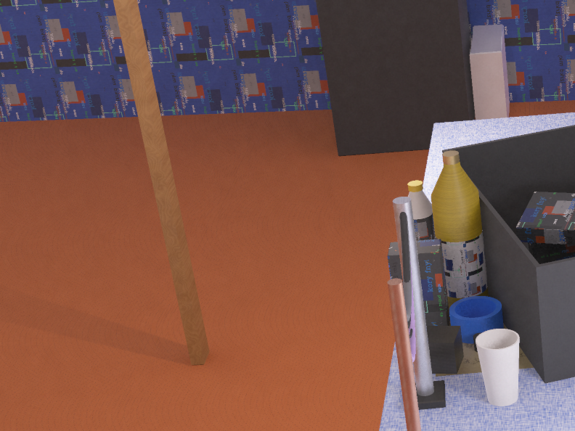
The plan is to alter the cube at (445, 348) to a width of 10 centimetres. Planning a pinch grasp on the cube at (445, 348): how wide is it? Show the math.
Distance ≈ 239.3 cm
Edges: (429, 351), (463, 347)
Size in pixels = sqrt((463 - 429)^2 + (351 - 347)^2) = 34 px
Focal length ≈ 1370 px
Real size = distance * size in pixels / focal length = 239.3 * 34 / 1370 = 5.9 cm
